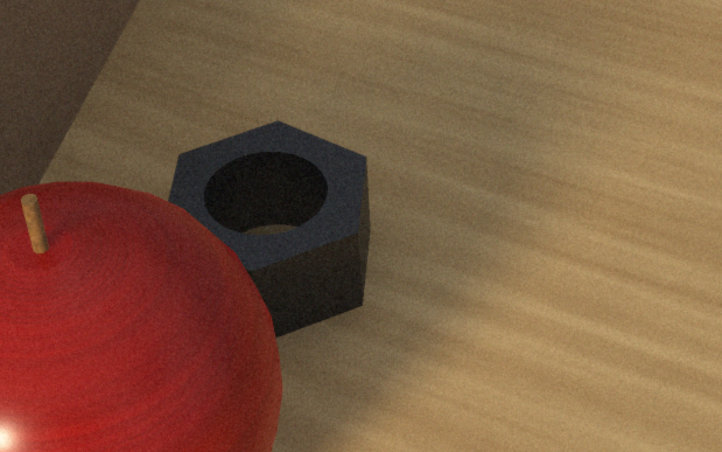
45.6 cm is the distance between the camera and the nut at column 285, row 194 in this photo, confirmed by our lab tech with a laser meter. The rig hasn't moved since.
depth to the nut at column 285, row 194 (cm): 45.6
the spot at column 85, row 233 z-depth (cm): 33.9
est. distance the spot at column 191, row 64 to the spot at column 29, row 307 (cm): 20.7
